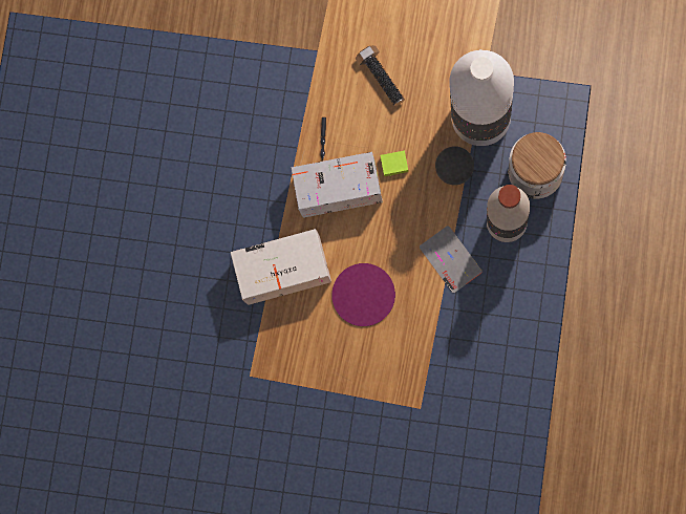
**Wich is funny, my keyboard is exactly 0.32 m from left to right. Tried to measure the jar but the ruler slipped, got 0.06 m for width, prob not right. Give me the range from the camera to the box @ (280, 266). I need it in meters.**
2.78 m from the camera.

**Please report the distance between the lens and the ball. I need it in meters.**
The depth is 2.82 m.

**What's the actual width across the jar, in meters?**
I'd say 0.08 m.

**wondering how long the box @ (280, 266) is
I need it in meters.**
0.13 m, roughly.

